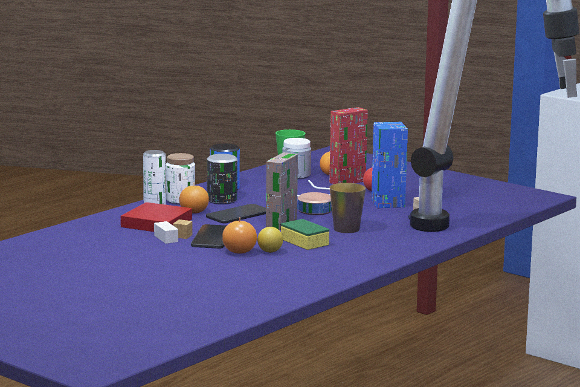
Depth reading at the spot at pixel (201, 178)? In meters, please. about 7.4 m
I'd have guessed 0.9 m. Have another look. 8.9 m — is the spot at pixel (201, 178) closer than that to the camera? yes
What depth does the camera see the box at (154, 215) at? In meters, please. about 3.7 m
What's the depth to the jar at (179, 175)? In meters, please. about 3.8 m
